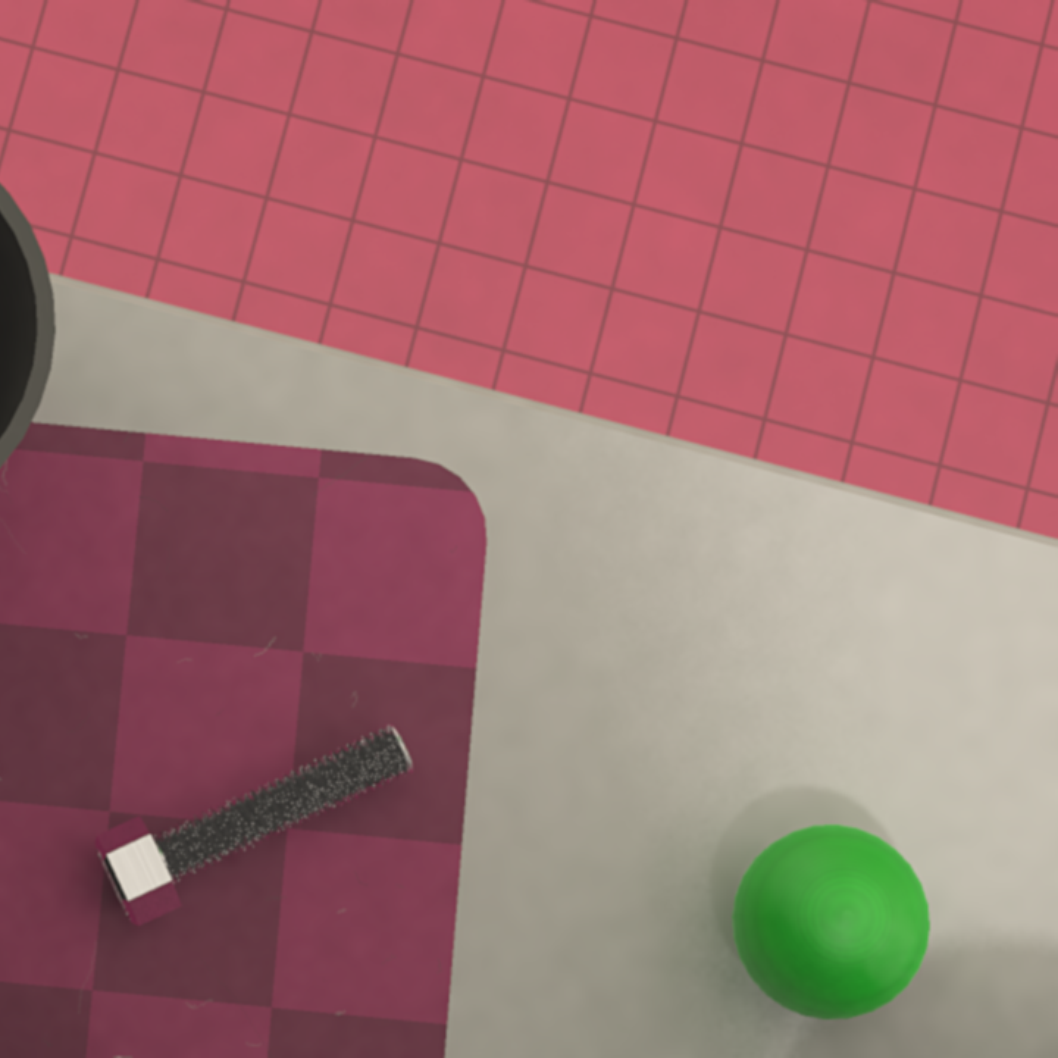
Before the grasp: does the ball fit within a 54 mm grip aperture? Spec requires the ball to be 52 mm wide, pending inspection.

yep

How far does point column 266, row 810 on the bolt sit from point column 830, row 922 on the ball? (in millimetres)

approx. 102 mm

